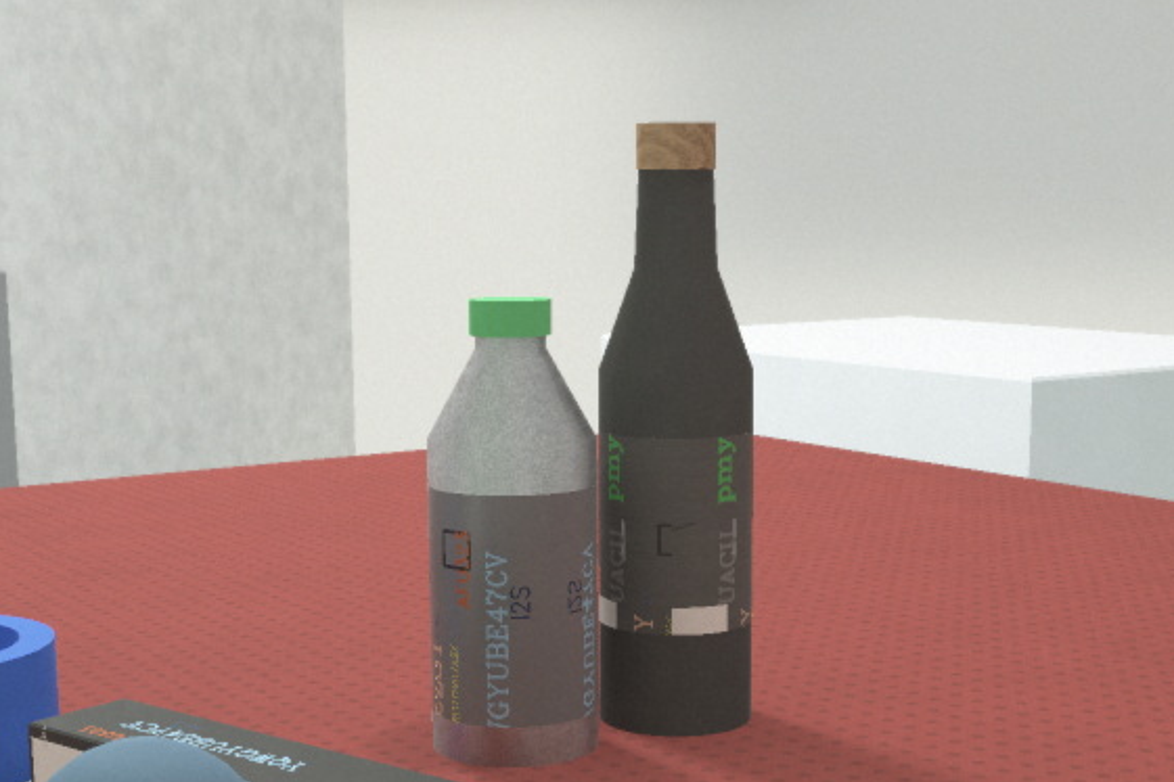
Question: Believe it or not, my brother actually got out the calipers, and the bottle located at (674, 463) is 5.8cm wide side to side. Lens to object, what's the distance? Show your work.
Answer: Actual size = 5.8 cm (given)
Endpoints: (599, 428), (752, 428)
Size in pixels = 752 − 599 = 153 px
Focal length ≈ 1930 px
Depth = focal length × actual size ÷ size in pixels = 1930 × 5.8 ÷ 153 = 73.2 cm
